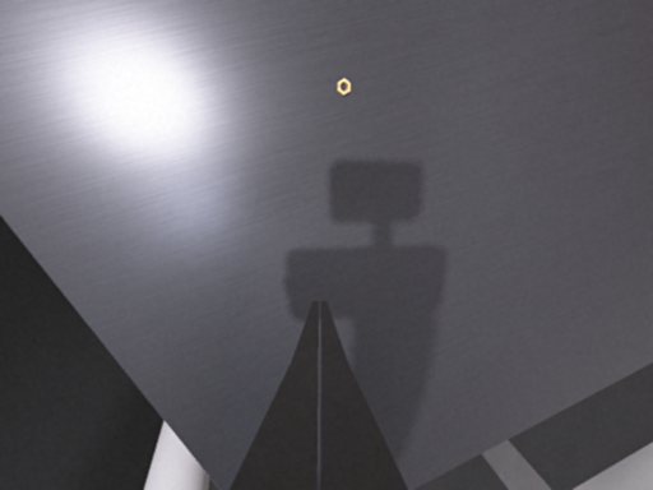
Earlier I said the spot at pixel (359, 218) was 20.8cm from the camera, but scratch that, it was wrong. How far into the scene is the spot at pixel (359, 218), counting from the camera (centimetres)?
Approximately 26.3cm.
